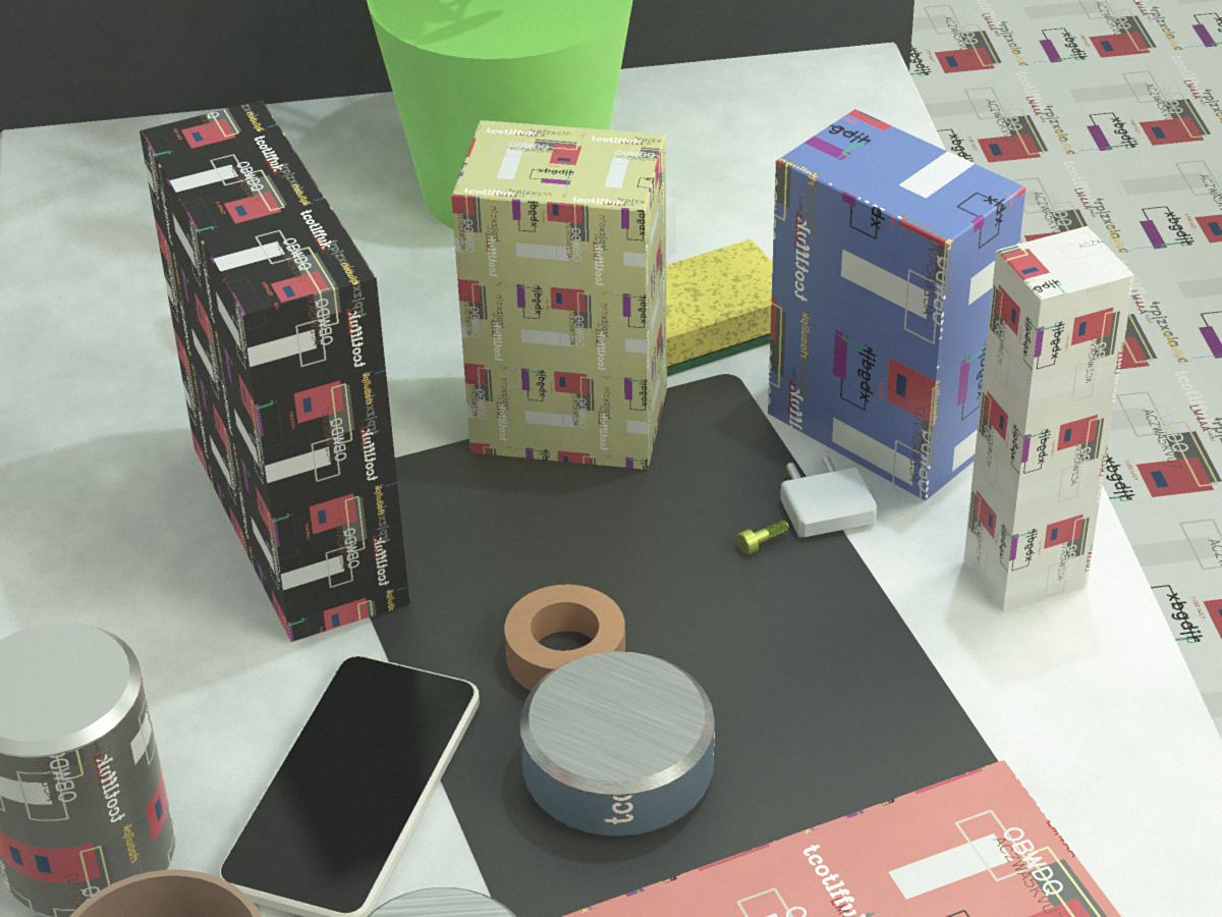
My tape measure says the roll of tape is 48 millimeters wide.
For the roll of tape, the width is 48 millimeters.
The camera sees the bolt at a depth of 977 millimeters.
